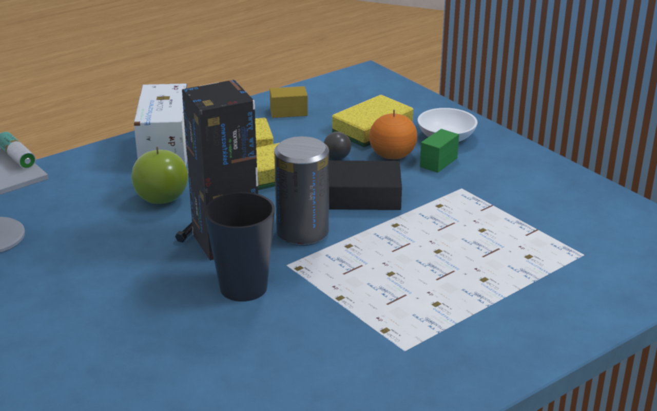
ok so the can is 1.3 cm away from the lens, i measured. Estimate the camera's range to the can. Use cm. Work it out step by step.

1.3 cm can't be right, so I'll go by the picture.
Physical size ≈ 13.3 cm
Edges: (301, 136), (301, 245)
Size in pixels = 245 − 136 = 109 px
Focal length ≈ 1040 px
Depth = focal length × physical size / size in pixels = 1040 × 13.3 / 109 = 126.9 cm
